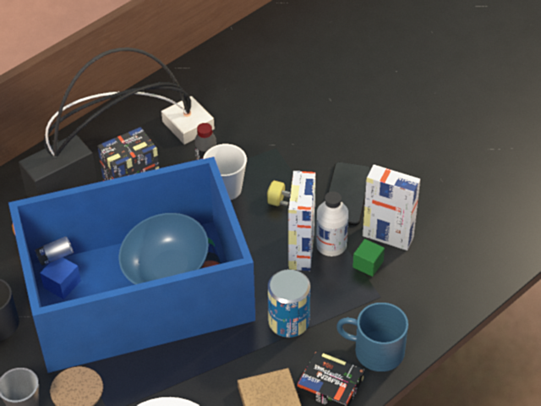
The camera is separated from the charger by 2.41 m.
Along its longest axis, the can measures 0.12 m.
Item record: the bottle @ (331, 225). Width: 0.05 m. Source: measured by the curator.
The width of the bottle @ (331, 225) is 0.05 m.
